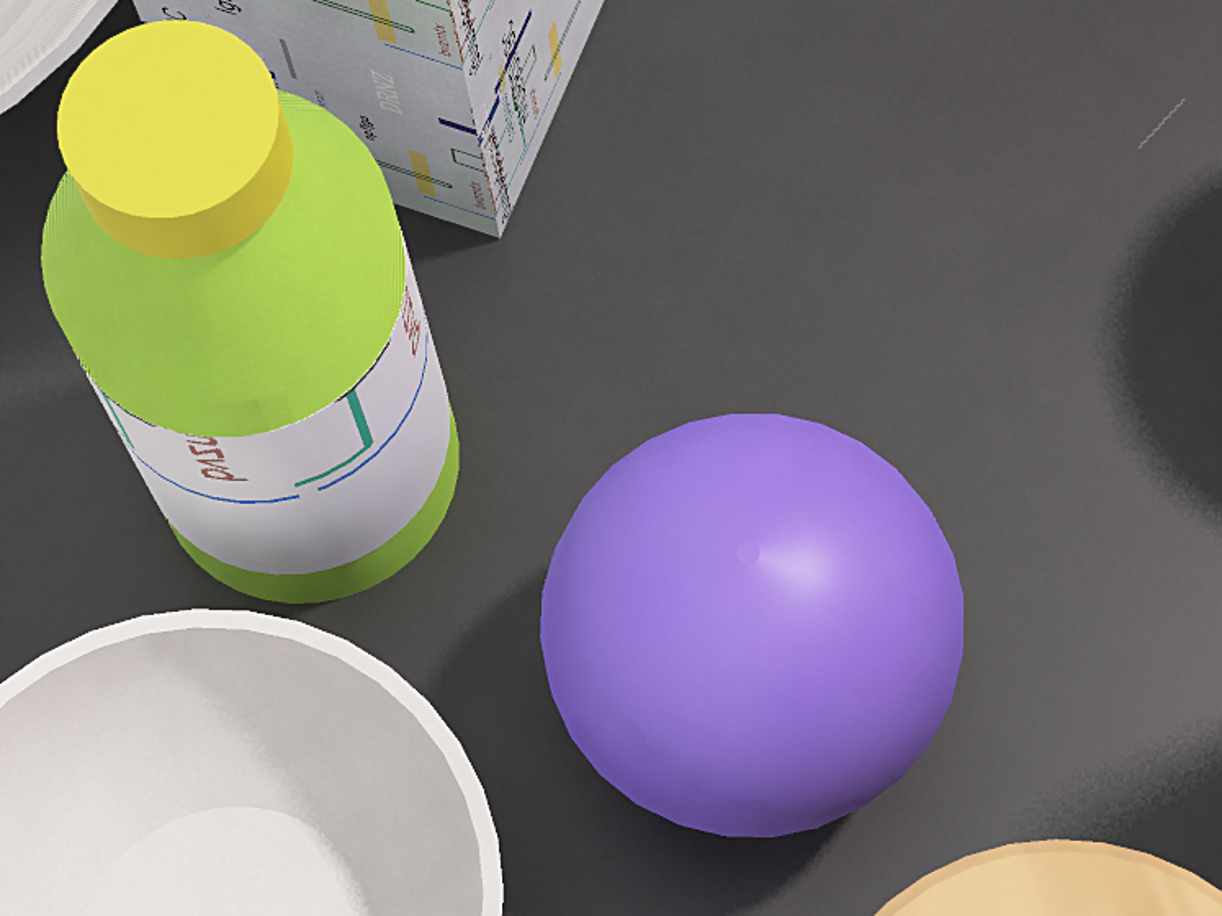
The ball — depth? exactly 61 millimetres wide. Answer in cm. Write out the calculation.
Actual size ≈ 6.1 cm (your figure)
Opposite edges: (542, 625), (962, 625)
Size in the image = 962 − 542 = 420 px
Focal length ≈ 3220 px
Distance from the camera = focal length × actual size ÷ size in the image = 3220 × 6.1 ÷ 420 = 46.8 cm
